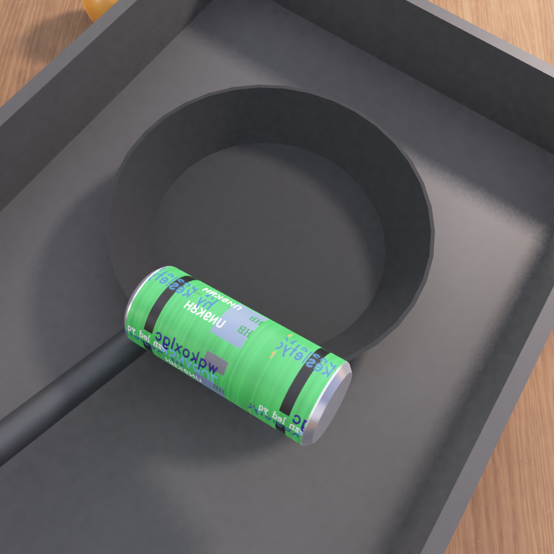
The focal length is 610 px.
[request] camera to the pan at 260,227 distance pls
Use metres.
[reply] 0.489m
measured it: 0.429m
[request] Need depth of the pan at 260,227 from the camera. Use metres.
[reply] 0.429m
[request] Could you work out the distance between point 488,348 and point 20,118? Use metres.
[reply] 0.339m
